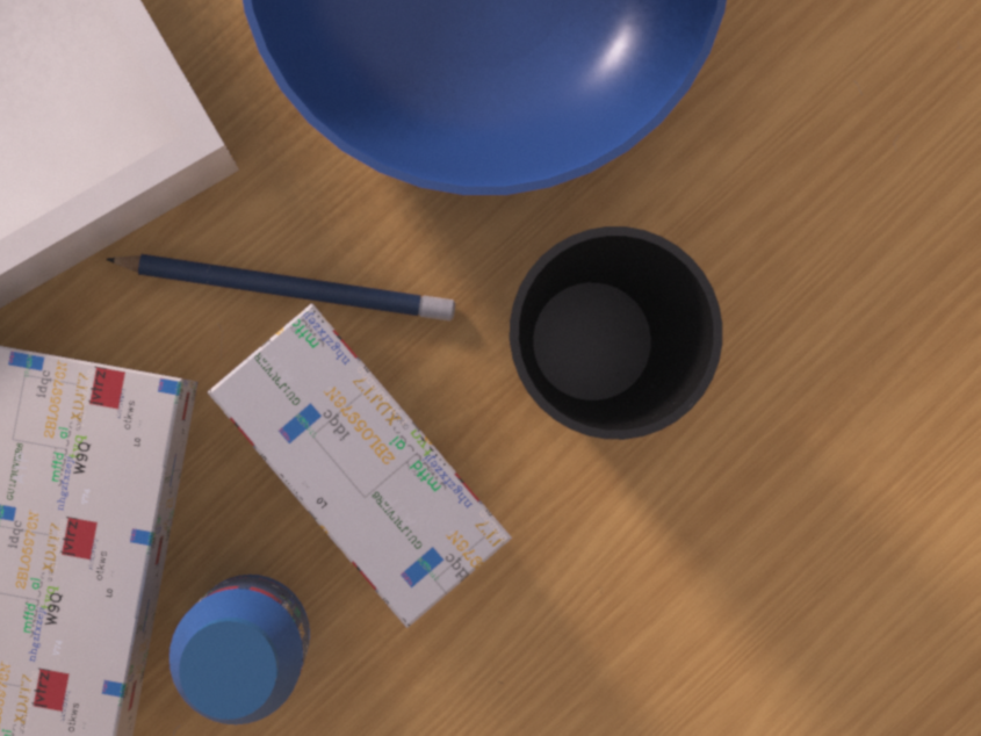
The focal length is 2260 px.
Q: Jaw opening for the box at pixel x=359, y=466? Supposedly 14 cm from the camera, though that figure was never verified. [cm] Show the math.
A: Depth ≈ 63.8 cm
Opposite edges: (307, 509), (411, 421)
Span in the image = √((411 − 307)² + (509 − 421)²) = 136 px
Physical span = depth × span in the image ÷ focal length = 63.8 × 136 ÷ 2260 = 3.8 cm
